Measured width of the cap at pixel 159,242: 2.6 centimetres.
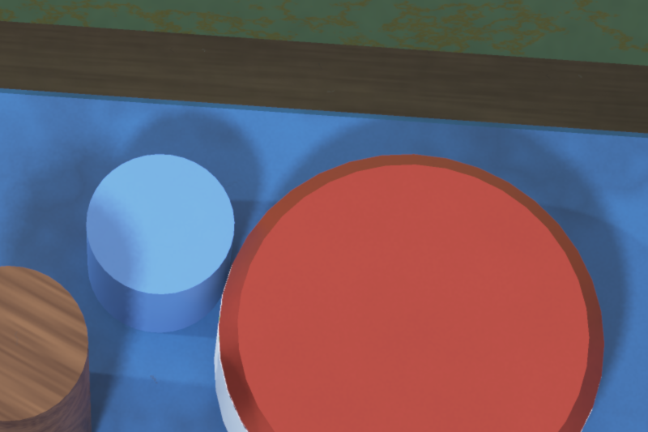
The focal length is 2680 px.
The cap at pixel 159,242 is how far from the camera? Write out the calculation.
Actual span: about 2.6 cm (your figure)
Endpoints: (87, 243), (232, 243)
Span in pixels = 232 - 87 = 145 px
Distance from the camera = focal length * actual span / span in pixels = 2680 * 2.6 / 145 = 48.1 cm
